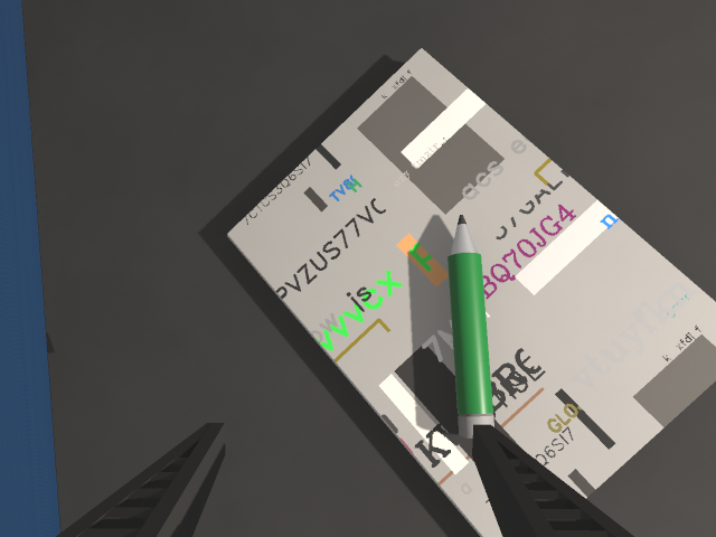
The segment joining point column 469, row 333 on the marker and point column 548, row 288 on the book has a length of 4.2 centimeters.
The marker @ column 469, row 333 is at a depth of 24.8 centimeters.
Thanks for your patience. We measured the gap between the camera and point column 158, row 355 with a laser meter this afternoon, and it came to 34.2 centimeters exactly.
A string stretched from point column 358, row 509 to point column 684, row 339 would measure 17.2 centimeters.
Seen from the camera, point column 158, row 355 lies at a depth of 34.2 centimeters.
